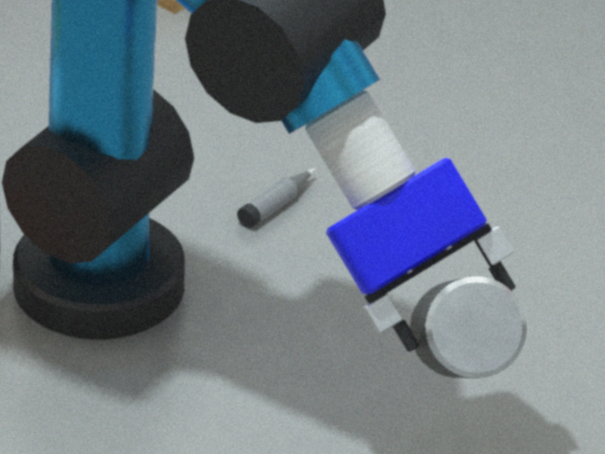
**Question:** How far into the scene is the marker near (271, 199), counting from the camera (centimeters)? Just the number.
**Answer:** 312

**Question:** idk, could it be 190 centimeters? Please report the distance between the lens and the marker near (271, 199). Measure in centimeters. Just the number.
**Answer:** 312

